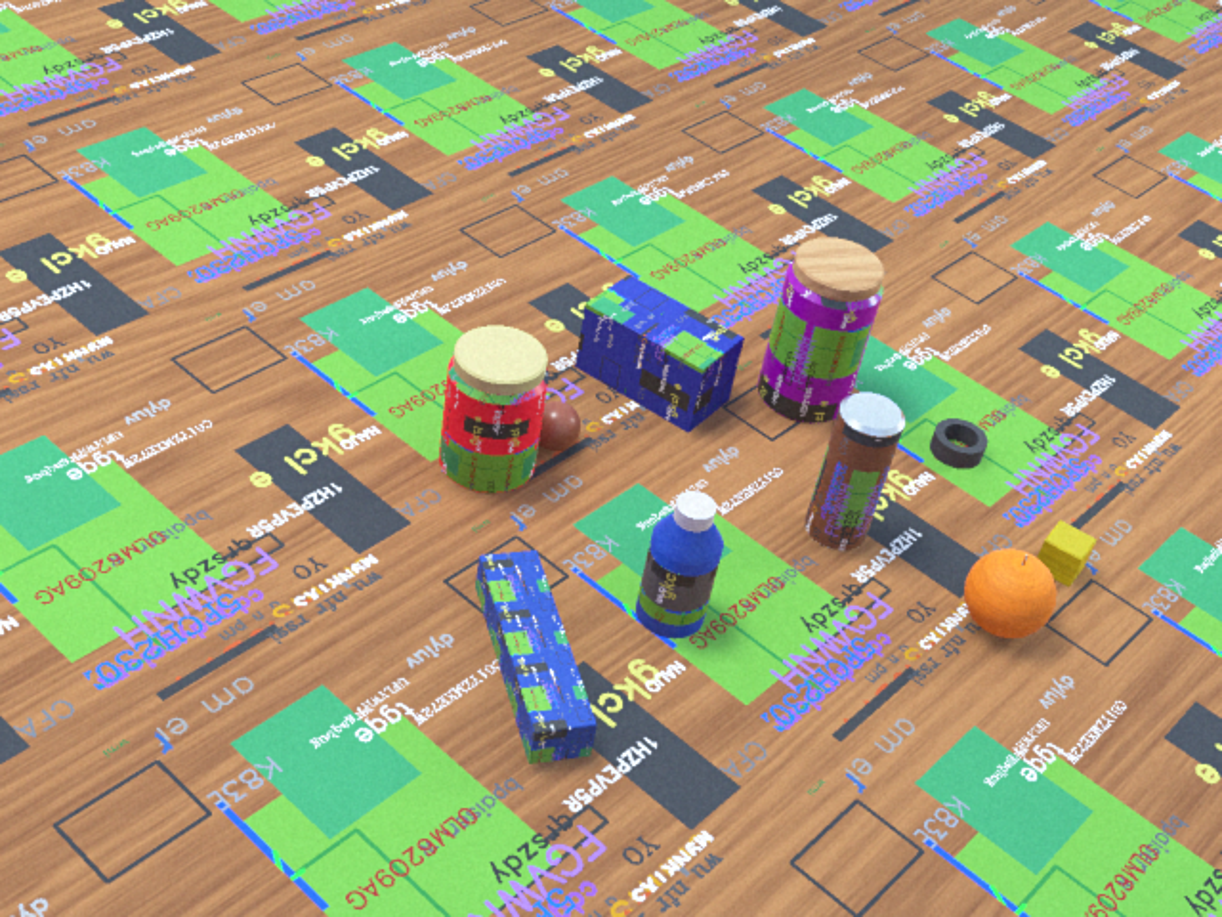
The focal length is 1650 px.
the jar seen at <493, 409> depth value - 1299 mm
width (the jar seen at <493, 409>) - 76 mm
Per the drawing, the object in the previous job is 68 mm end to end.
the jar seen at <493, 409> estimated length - 136 mm
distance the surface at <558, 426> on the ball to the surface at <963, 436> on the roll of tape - 385 mm
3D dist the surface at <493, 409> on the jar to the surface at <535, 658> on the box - 216 mm
